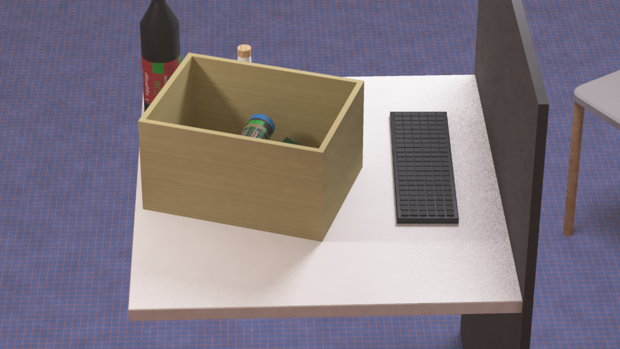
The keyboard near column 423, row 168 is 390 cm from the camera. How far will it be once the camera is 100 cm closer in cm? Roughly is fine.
Going by the figure you gave, it's 290 cm.
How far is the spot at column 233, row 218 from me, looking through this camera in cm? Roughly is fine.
375 cm from the camera.
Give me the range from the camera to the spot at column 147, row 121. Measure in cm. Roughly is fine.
The camera is 369 cm from the spot at column 147, row 121.
